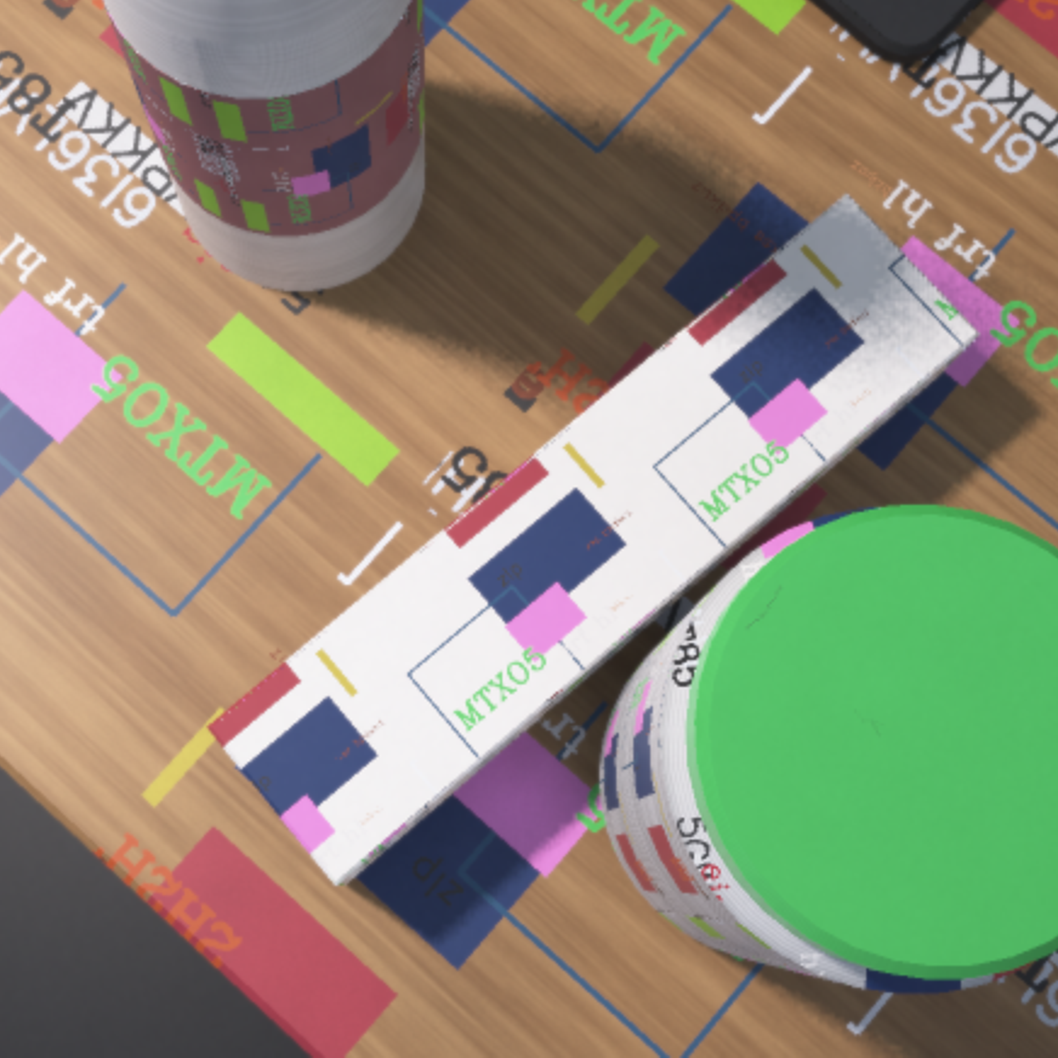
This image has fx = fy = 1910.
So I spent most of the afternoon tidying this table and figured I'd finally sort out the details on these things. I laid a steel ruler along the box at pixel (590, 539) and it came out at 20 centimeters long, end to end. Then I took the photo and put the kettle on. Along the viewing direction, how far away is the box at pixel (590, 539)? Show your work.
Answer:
Physical size = 20.0 cm (as stated)
Edge pixels: (274, 806), (910, 262)
Size in pixels = √((910 − 274)² + (806 − 262)²) = 837 px
Distance from the camera = focal length × physical size / size in pixels = 1910 × 20.0 / 837 = 45.6 cm
